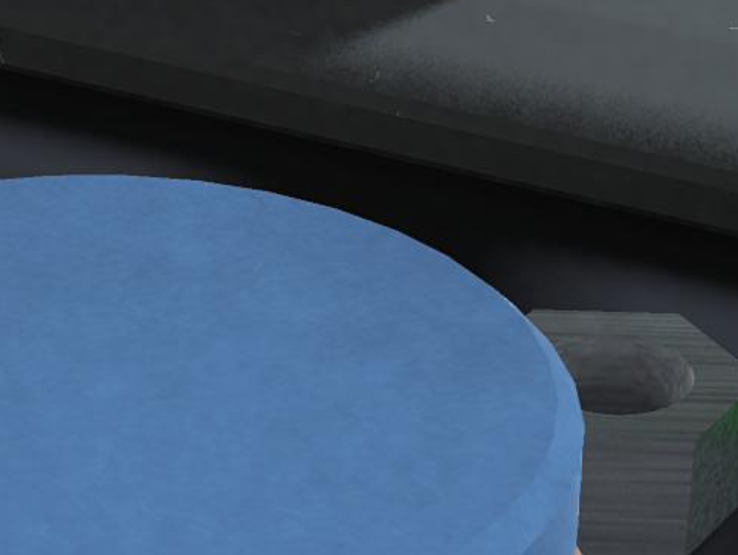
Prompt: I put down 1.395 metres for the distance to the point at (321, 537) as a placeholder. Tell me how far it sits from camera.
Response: 0.271 metres

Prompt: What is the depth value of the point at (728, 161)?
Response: 0.571 metres

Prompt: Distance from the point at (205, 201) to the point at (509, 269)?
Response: 0.25 metres

